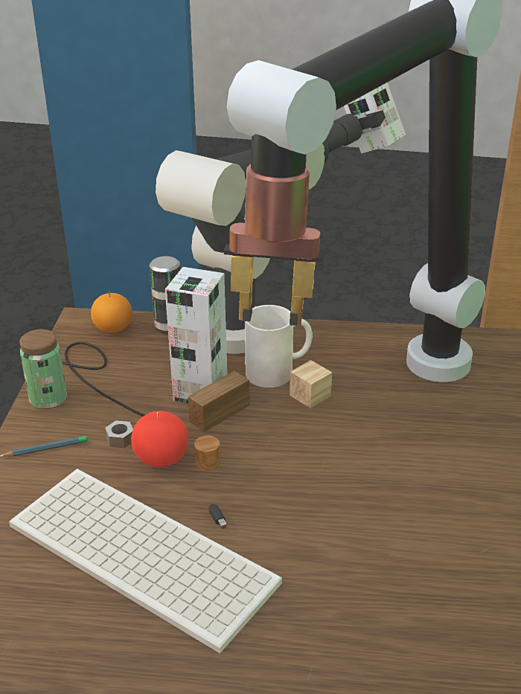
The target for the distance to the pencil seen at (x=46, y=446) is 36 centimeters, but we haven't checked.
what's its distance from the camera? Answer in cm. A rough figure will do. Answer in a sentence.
Seen from the camera, the pencil seen at (x=46, y=446) lies at a depth of 135 centimeters.
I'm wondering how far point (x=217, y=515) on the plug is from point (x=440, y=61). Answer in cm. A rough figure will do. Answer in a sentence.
The direct distance between point (x=217, y=515) on the plug and point (x=440, y=61) works out to 67 centimeters.
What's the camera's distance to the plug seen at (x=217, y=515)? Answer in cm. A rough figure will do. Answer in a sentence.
The z-distance from the camera to the plug seen at (x=217, y=515) is 122 centimeters.
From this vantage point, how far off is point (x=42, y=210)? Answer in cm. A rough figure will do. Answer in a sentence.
The depth of point (x=42, y=210) is 417 centimeters.
